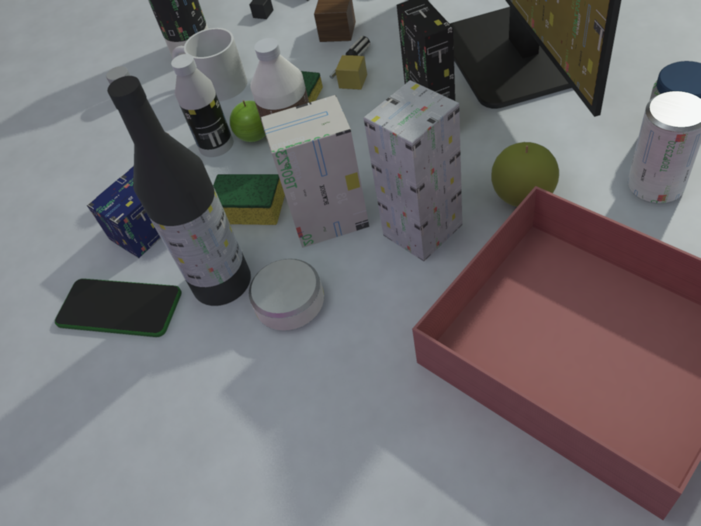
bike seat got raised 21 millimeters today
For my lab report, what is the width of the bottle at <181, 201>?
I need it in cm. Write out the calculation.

Depth ≈ 69.7 cm
Endpoints: (143, 207), (206, 172)
Apparent span = sqrt((206 - 143)^2 + (207 - 172)^2) = 72 px
Focal length ≈ 680 px
Real span = depth * apparent span / focal length = 69.7 * 72 / 680 = 7.4 cm
